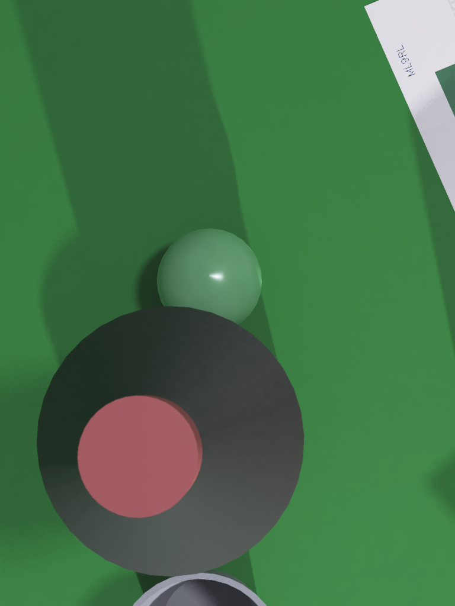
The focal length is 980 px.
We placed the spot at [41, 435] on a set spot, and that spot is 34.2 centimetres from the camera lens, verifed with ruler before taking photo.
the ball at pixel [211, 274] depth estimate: 54 centimetres
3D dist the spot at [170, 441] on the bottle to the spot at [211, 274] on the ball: 28.4 centimetres
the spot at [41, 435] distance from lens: 34.2 centimetres
